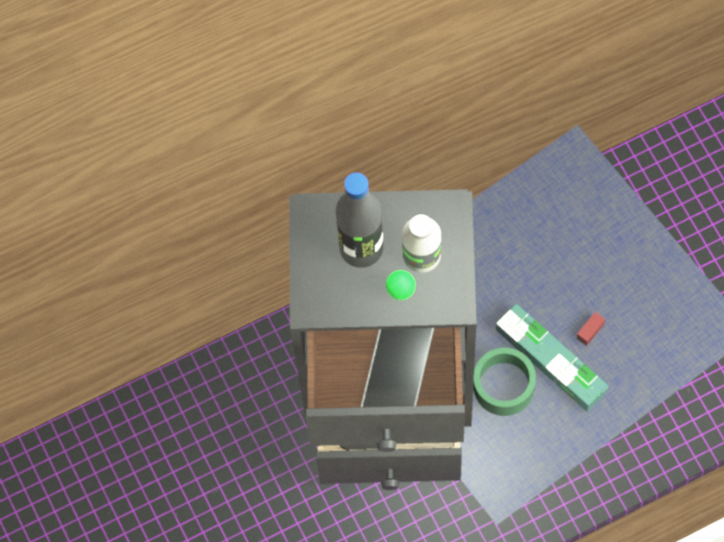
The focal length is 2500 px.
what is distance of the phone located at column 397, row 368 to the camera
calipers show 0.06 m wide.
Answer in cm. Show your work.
Physical size = 6.0 cm (given)
Edges: (372, 361), (422, 373)
Size in the image = √((422 − 372)² + (373 − 361)²) = 51 px
Distance = focal length × physical size / size in the image = 2500 × 6.0 / 51 = 294.1 cm
